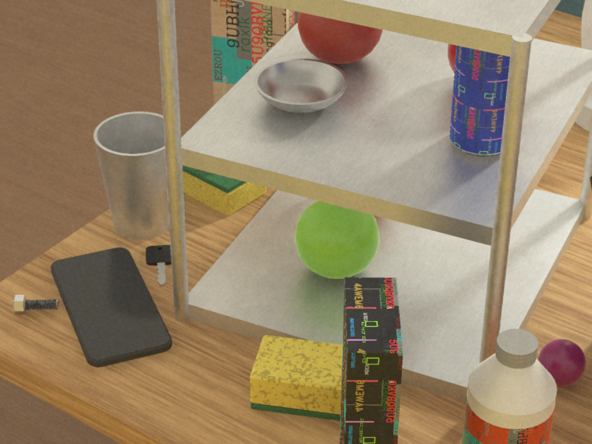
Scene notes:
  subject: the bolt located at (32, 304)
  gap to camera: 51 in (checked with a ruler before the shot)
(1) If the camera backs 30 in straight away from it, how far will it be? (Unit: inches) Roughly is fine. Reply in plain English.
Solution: It works out to 81 in.
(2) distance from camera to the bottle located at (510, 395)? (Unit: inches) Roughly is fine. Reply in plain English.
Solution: The depth is 41 in.
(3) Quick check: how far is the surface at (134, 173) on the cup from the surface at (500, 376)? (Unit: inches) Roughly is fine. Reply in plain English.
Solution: I get 17 in.
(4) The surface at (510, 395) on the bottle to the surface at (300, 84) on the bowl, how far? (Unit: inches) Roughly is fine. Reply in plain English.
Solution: Straight line: 14 in.
